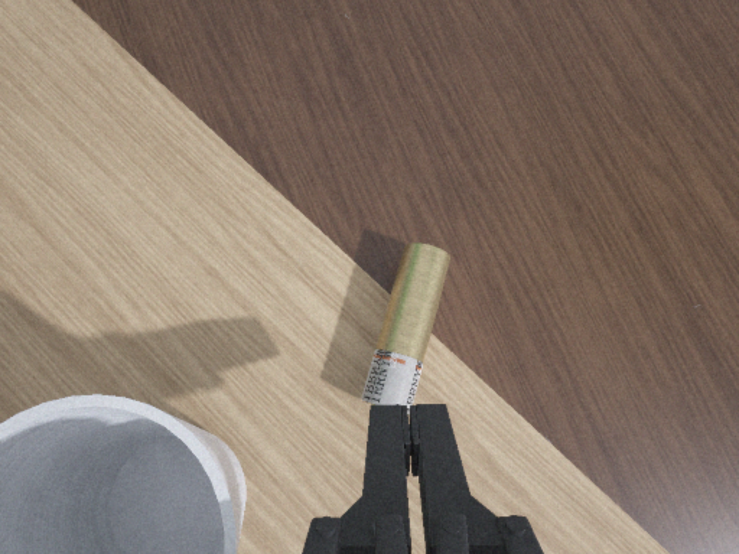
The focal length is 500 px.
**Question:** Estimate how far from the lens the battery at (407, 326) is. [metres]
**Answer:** 0.204

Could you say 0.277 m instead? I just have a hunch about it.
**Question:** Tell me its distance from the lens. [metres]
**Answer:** 0.204

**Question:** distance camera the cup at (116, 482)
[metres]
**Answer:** 0.199

